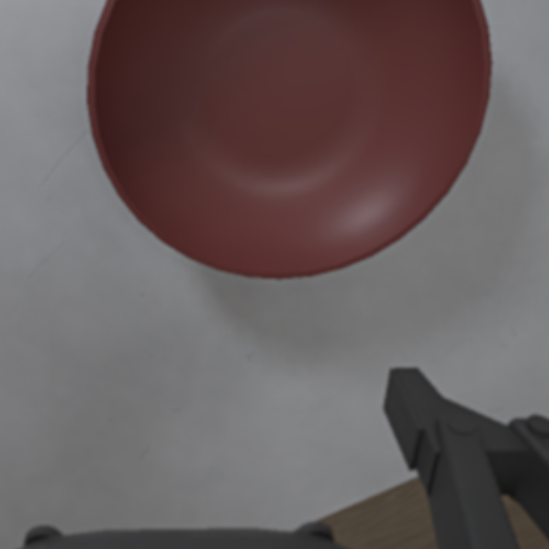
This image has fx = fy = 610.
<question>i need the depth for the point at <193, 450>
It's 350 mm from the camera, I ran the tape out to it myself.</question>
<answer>350 mm.</answer>
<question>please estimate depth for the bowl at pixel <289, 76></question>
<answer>256 mm from the camera.</answer>
